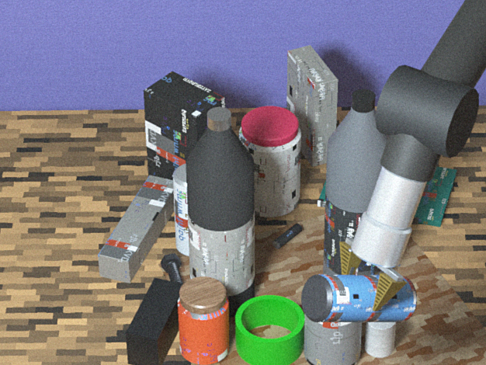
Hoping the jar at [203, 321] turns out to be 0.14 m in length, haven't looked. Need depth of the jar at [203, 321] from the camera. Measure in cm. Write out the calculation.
Actual size ≈ 11.6 cm
Edge pixels: (201, 276), (205, 363)
Apparent size = √((205 − 201)² + (363 − 276)²) = 87 px
Focal length ≈ 1700 px
Depth = focal length × actual size / apparent size = 1700 × 11.6 / 87 = 226.7 cm
